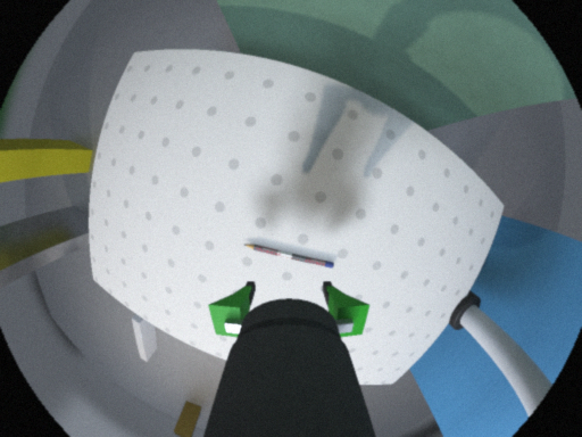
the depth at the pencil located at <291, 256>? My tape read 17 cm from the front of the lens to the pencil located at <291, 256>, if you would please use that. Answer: 17 cm
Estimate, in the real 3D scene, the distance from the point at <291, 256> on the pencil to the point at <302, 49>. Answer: 45 cm
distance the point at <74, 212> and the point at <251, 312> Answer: 135 cm
